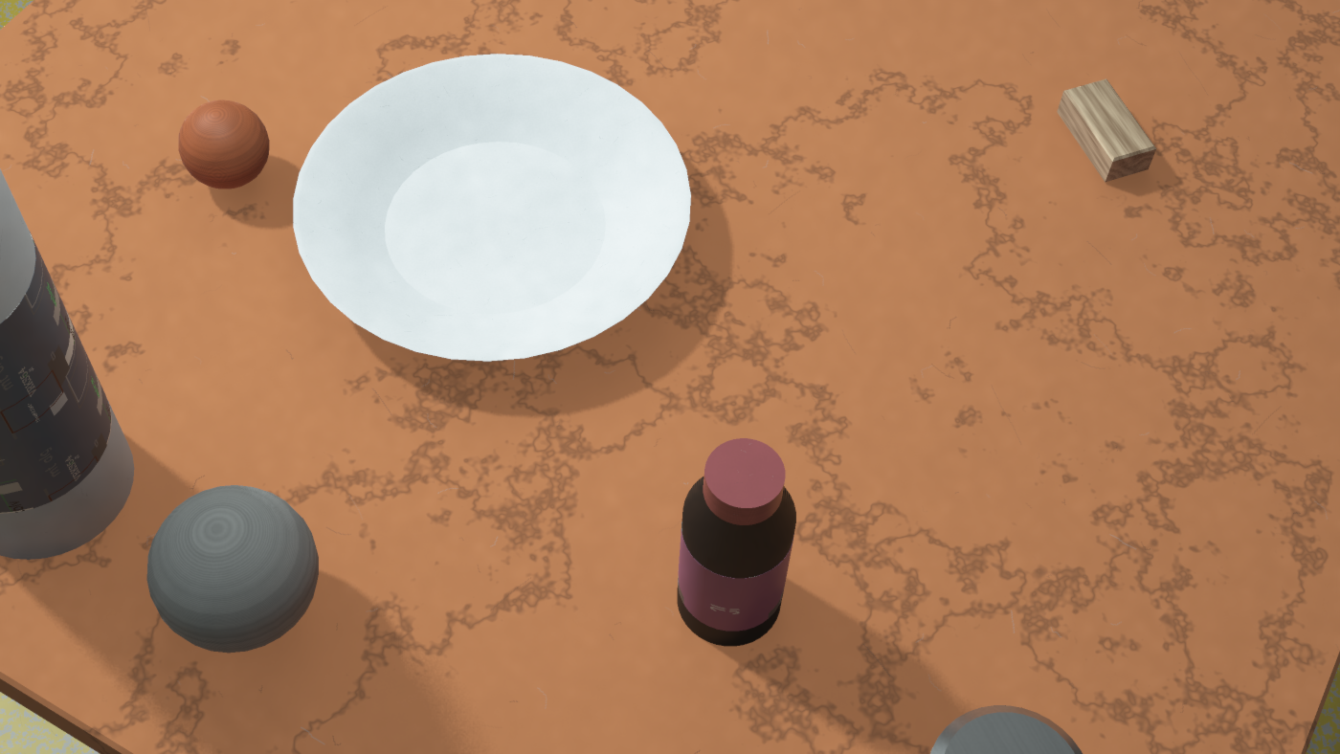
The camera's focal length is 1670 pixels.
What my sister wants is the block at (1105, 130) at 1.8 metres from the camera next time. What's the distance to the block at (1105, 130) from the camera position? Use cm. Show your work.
Actual size ≈ 3.0 cm
Edges: (1081, 147), (1130, 113)
Apparent size = √((1130 - 1081)² + (147 - 113)²) = 60 px
Depth = focal length × actual size / apparent size = 1670 × 3.0 / 60 = 83.5 cm
